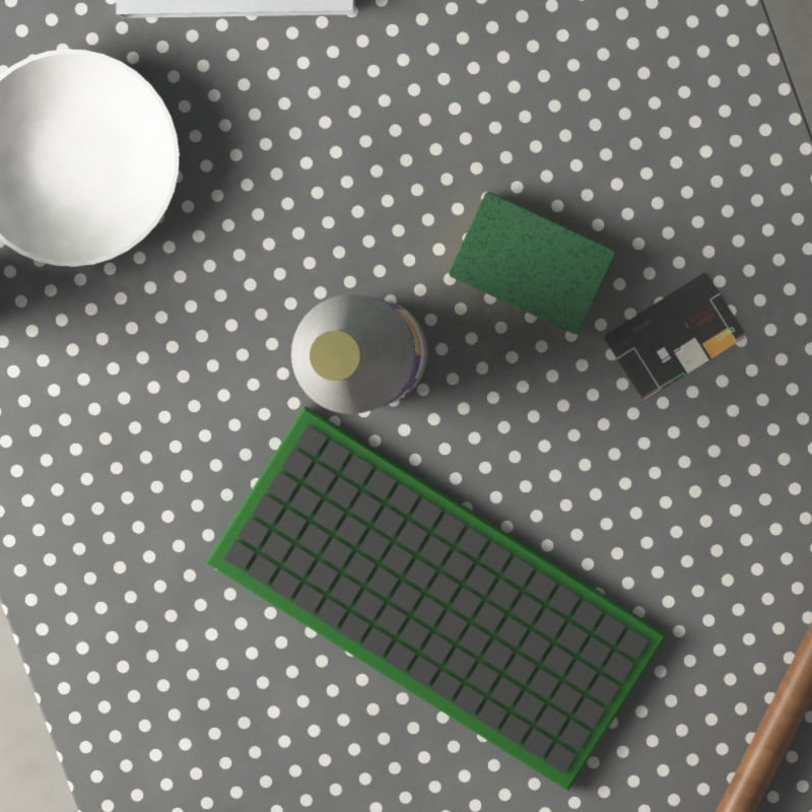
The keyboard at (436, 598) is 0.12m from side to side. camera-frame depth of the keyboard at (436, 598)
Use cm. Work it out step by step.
Actual span ≈ 12.0 cm (from the question)
Edges: (387, 676), (486, 520)
Apparent span = √((486 - 387)² + (676 - 520)²) = 185 px
Focal length ≈ 2690 px
Distance = focal length × actual span / apparent span = 2690 × 12.0 / 185 = 174.5 cm
